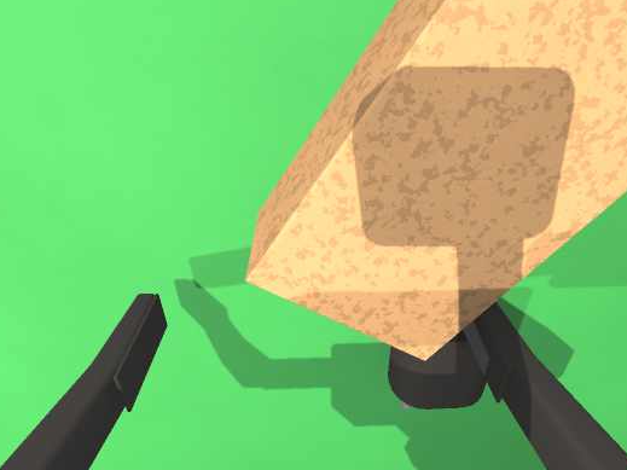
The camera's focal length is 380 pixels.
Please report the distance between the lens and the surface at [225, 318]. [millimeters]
~147 mm
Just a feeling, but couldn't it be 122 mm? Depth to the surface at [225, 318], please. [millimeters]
~147 mm
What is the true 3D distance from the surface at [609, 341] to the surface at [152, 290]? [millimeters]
~184 mm
